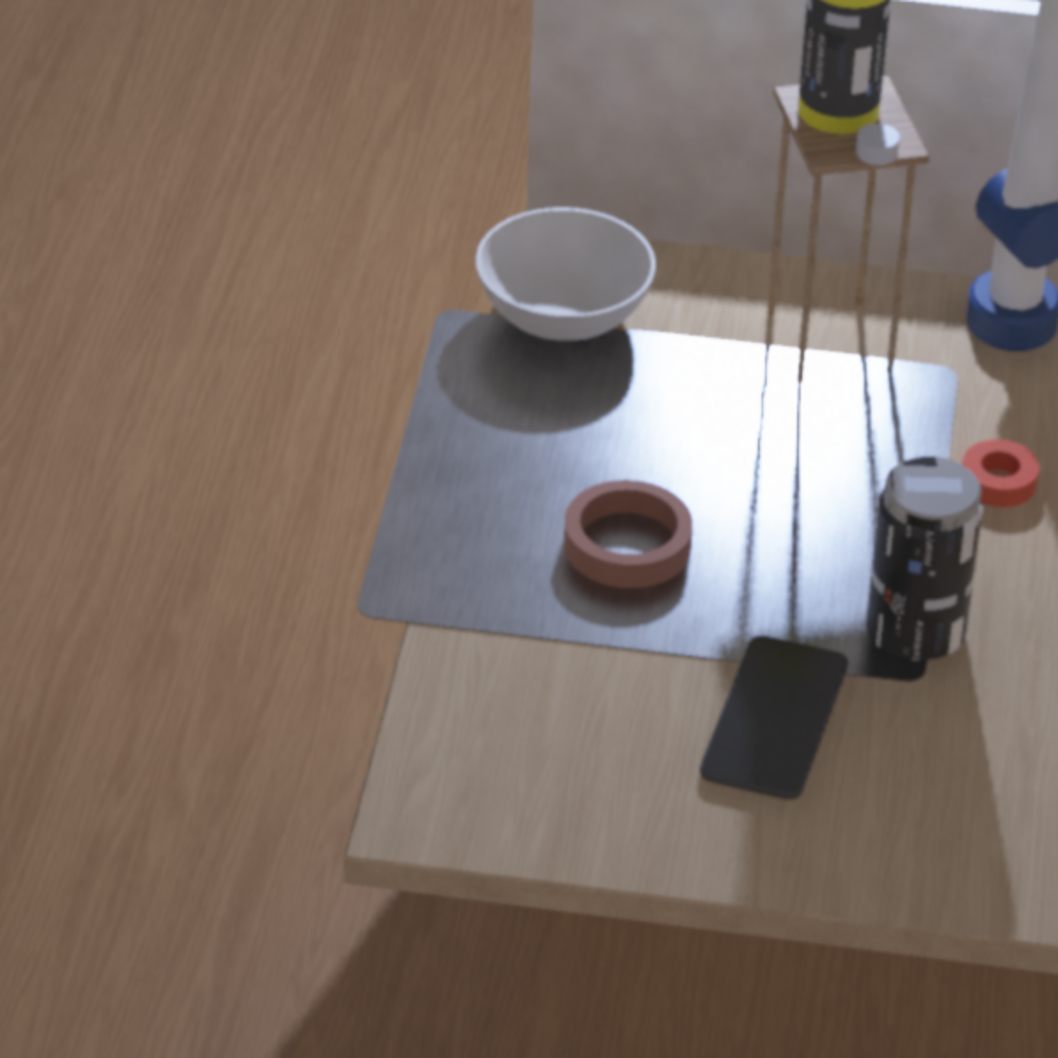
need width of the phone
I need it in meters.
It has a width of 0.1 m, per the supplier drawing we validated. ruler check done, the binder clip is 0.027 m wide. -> 0.1 m.
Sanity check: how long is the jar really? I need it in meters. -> 0.2 m.
